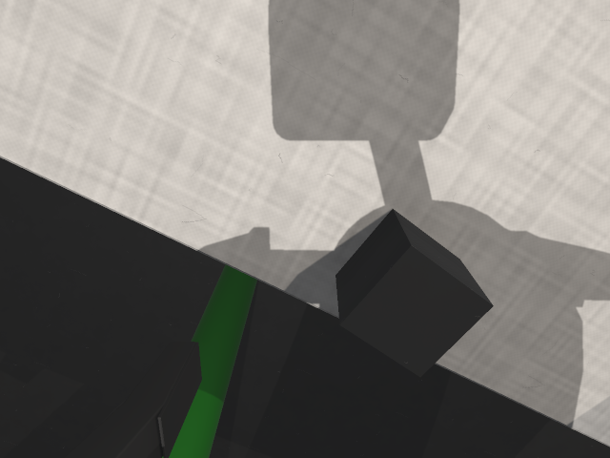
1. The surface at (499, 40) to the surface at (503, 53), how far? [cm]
approximately 0.6 cm
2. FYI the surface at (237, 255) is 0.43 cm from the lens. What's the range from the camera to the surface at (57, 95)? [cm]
approximately 21 cm
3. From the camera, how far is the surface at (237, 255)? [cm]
It looks closer to 23.7 cm, so I'd double-check that 0.43 cm.
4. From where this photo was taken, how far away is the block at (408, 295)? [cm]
approximately 18.8 cm
